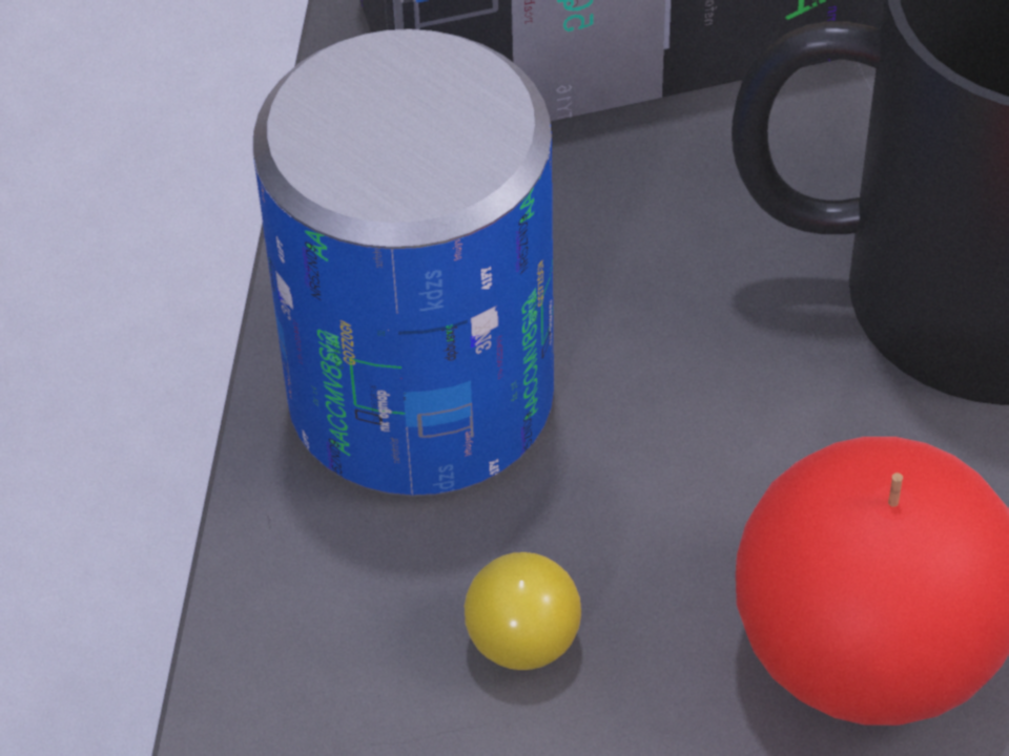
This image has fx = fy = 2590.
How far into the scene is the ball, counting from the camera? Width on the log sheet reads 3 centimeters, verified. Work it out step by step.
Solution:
Physical span = 3.0 cm (from the question)
Edges: (465, 611), (580, 611)
Span in pixels = 580 − 465 = 115 px
Depth = focal length × physical span / span in pixels = 2590 × 3.0 / 115 = 67.6 cm
